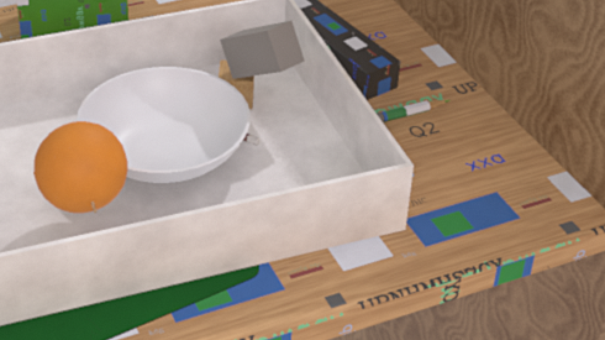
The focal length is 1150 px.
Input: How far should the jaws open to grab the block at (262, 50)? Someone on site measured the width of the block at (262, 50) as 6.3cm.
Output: 6.3cm
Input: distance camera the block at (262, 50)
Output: 150.1cm
